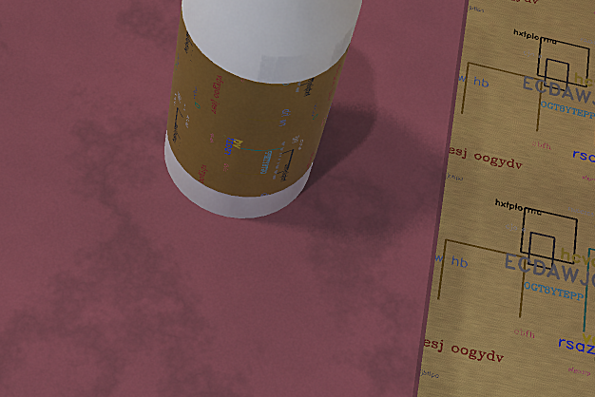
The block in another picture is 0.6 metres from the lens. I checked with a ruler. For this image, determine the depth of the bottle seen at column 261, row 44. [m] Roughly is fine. Roughly 0.38 metres
